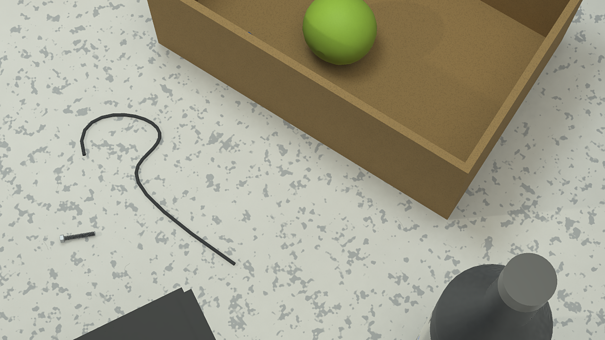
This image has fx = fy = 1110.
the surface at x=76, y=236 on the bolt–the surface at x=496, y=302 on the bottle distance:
16.3 inches
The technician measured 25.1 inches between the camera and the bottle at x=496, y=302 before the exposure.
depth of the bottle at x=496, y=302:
25.1 inches
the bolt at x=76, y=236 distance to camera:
36.3 inches
